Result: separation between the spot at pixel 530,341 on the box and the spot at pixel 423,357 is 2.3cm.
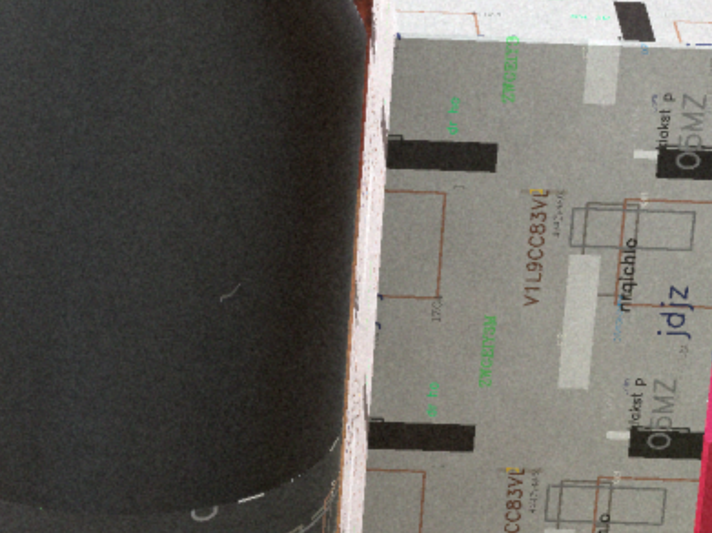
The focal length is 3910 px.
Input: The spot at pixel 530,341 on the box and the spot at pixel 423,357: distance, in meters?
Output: 0.023
